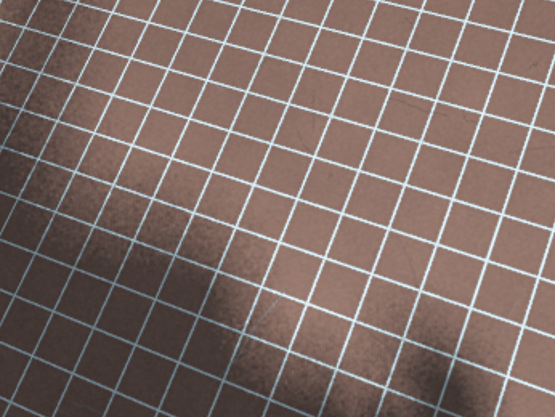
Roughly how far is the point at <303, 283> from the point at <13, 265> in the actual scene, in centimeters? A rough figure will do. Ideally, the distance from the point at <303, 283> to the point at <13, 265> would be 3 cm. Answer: Around 7 cm, point to point.
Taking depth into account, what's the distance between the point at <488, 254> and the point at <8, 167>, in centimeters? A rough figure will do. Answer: Roughly 11 cm in a straight line.
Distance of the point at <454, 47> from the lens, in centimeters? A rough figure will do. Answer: I'd estimate 16 cm.
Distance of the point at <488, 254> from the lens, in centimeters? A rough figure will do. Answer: The depth is 14 cm.
